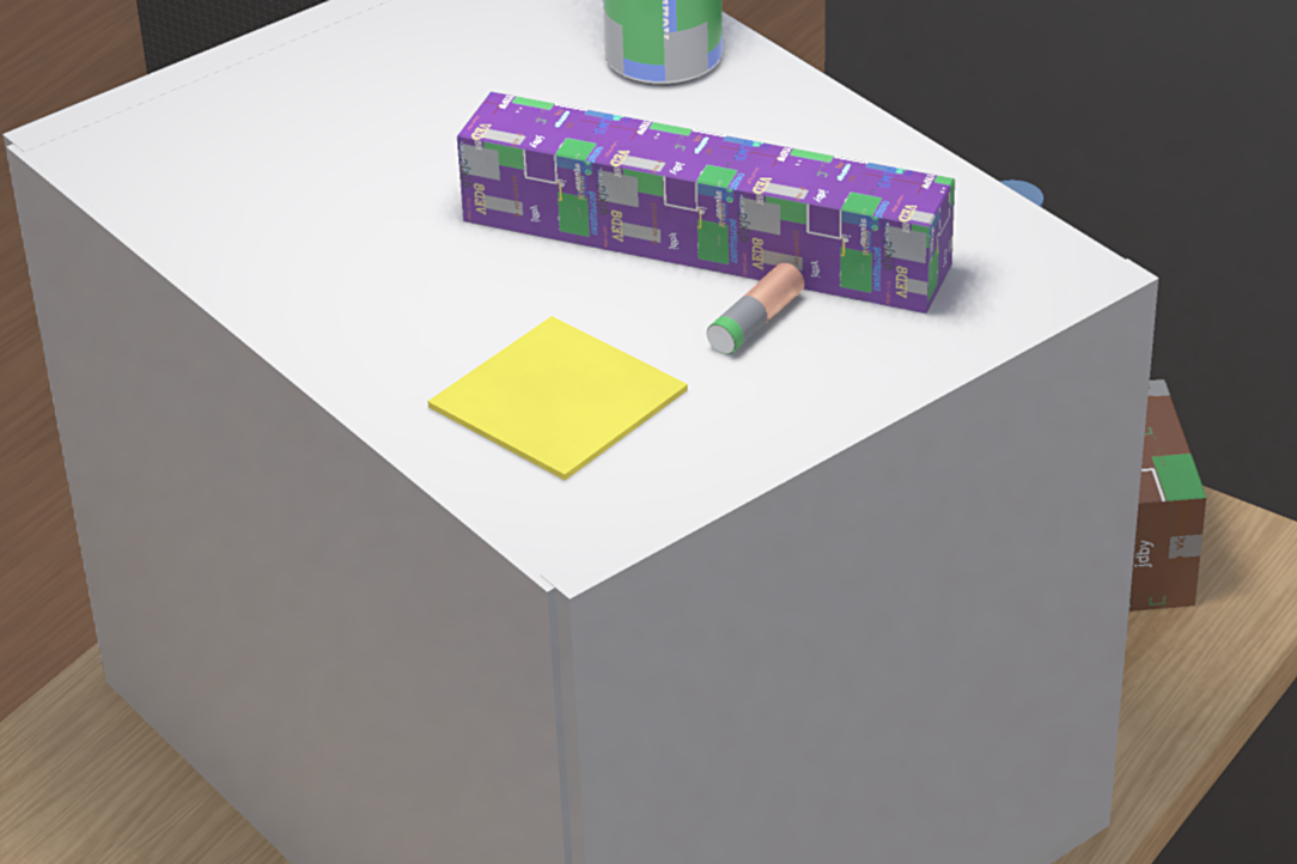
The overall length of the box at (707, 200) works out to 21 cm.
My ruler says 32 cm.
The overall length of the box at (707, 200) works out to 32 cm.
